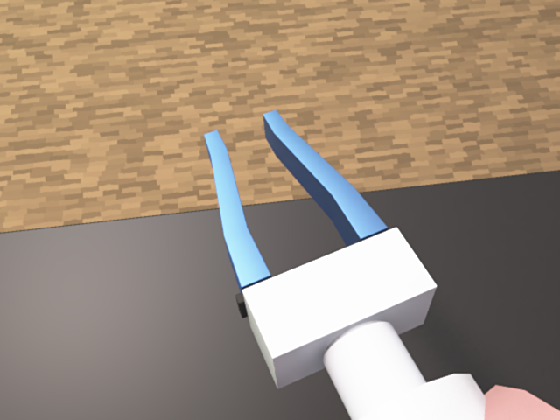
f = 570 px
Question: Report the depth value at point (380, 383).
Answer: 10.3 inches.

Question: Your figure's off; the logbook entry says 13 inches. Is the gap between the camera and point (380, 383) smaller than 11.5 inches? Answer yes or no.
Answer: No.

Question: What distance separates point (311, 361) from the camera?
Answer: 14.6 inches.

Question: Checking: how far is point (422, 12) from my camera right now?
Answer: 81.6 inches.

